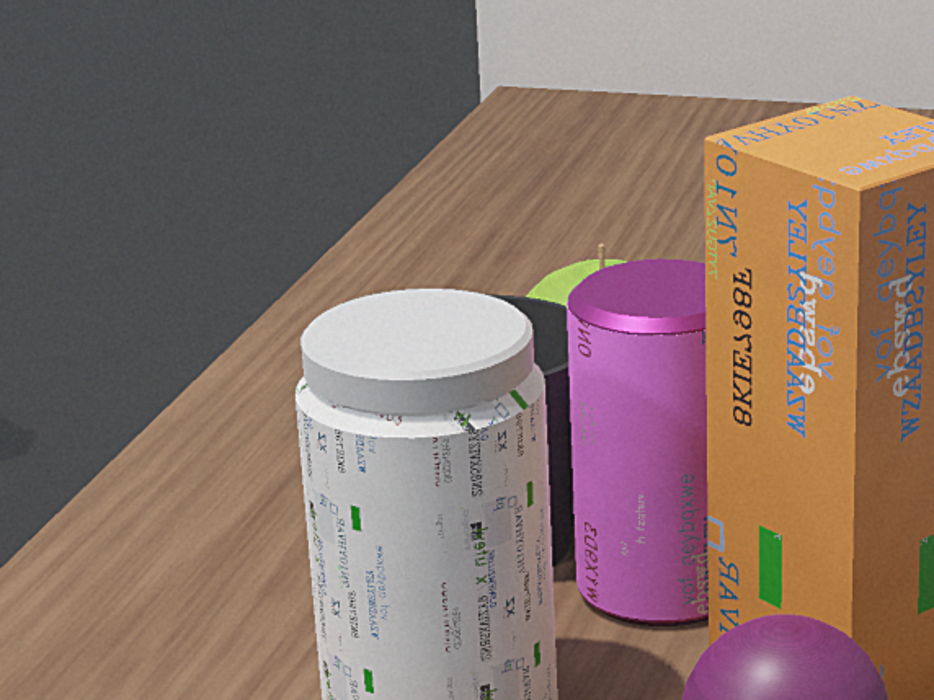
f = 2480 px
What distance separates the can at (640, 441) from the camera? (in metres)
~0.874 metres
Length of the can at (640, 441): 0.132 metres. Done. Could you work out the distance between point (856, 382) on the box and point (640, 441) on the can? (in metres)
~0.121 metres
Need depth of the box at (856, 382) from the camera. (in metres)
~0.777 metres
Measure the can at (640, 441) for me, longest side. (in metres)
0.132 metres
